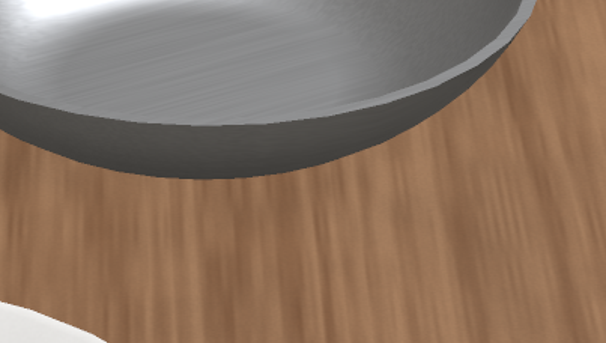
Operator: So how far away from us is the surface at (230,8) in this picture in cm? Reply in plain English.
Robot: Looks like 82.4cm.
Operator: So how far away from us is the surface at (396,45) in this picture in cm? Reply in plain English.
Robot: 80.3cm from the camera.
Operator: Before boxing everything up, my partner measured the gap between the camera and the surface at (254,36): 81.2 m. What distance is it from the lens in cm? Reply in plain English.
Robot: Roughly 81.2cm. The 81.2 m figure must have the wrong number or unit.
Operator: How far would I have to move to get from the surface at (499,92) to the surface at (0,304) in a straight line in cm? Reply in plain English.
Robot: About 16.8cm, straight-line.
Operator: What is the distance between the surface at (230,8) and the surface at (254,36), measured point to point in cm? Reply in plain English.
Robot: I get 1.5cm.
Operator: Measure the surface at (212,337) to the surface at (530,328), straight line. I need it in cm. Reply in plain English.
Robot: Just about 6.5cm.
